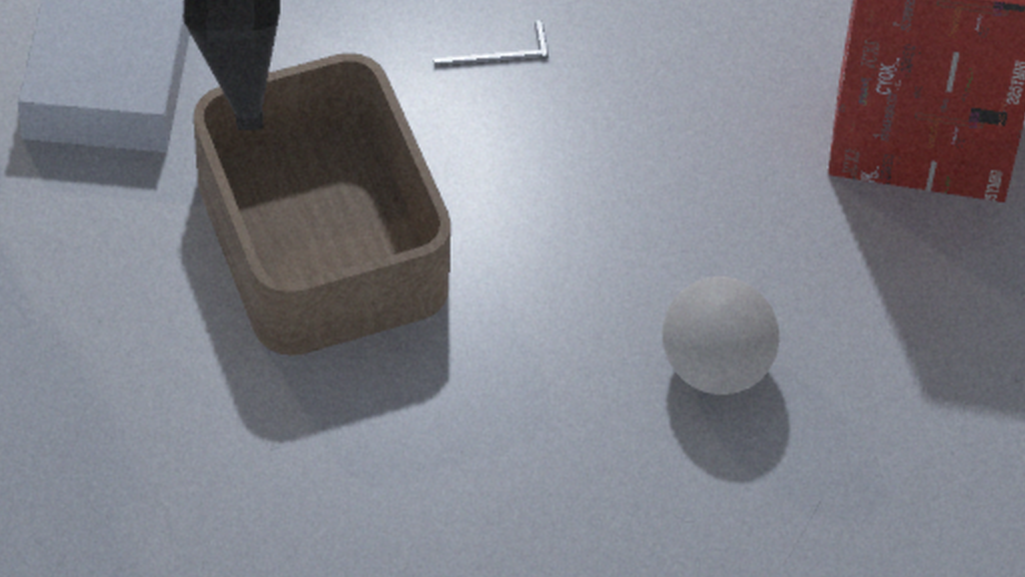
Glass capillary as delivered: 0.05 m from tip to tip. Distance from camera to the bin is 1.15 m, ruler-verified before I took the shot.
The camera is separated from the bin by 1.15 m.
